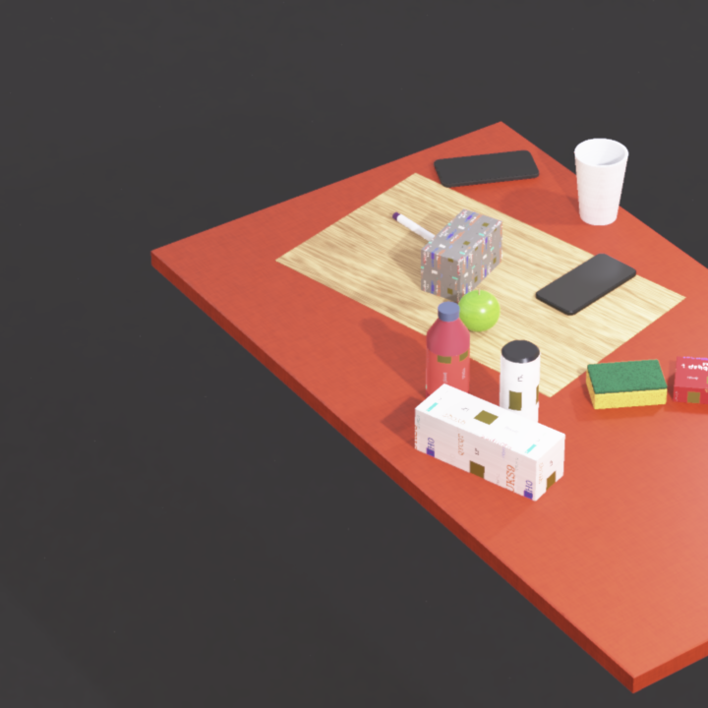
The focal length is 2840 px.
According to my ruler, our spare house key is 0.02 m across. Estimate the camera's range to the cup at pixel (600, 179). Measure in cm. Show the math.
True size ≈ 6.8 cm
Opposite edges: (577, 181), (622, 181)
Size in pixels = 622 − 577 = 45 px
Depth = focal length × true size / size in pixels = 2840 × 6.8 / 45 = 429.2 cm
